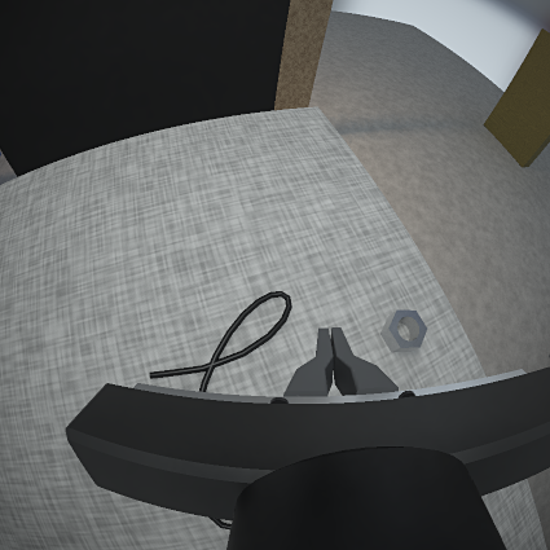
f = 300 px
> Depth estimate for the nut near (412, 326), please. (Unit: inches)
9
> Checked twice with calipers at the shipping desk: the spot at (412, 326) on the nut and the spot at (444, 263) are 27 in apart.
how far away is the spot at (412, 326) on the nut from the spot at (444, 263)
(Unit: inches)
27
